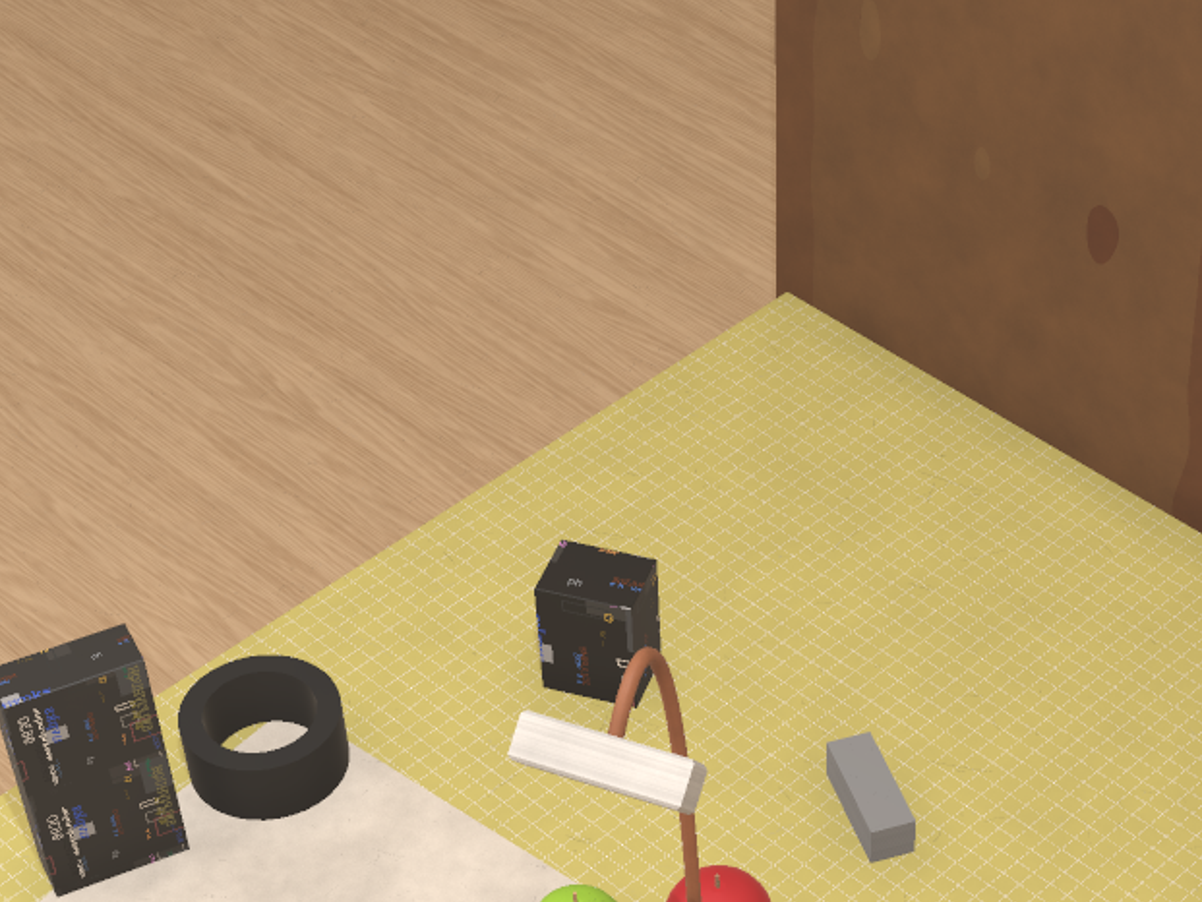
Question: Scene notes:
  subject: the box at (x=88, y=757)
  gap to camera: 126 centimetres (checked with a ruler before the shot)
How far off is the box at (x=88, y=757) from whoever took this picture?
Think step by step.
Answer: Depth: about 126.0 cm (from the question)
So the depth is 126.0 cm.
